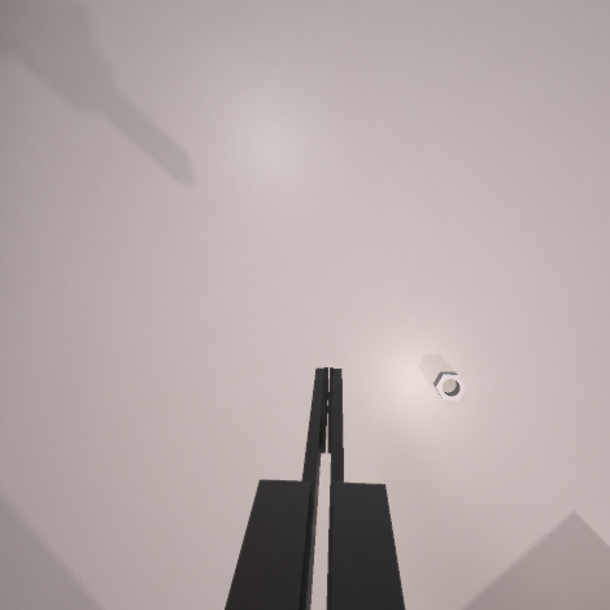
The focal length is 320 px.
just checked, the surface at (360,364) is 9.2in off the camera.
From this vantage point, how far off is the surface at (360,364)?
You said it's 9.2in.
